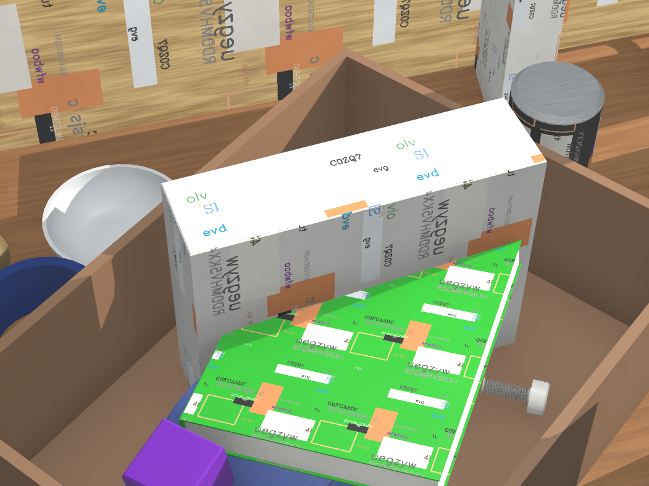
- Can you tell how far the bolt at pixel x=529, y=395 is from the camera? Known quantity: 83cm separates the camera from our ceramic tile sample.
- It's roughly 93cm from the lens.
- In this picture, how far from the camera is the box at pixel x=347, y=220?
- Maybe 82cm.
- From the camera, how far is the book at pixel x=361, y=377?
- Estimated at 82cm.
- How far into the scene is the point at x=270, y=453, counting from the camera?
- The camera is 81cm from the point at x=270, y=453.
